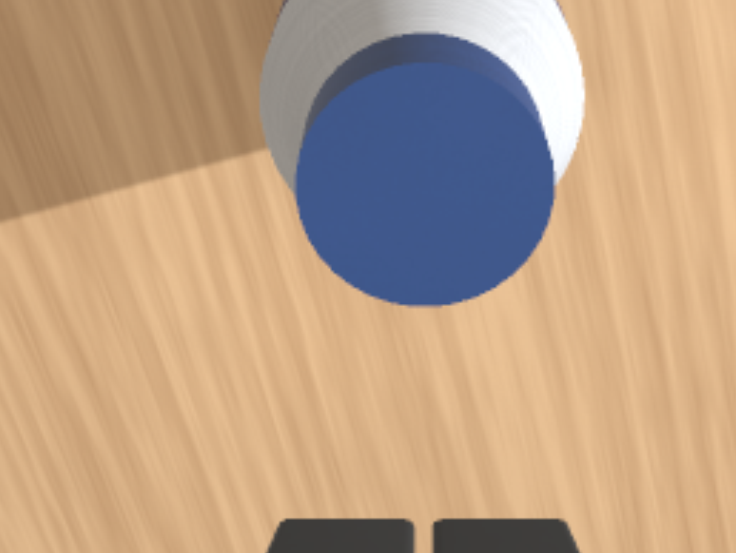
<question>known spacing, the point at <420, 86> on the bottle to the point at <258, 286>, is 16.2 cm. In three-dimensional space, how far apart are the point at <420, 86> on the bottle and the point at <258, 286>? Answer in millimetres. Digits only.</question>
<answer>162</answer>
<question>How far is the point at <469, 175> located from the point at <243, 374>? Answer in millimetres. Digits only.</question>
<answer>172</answer>
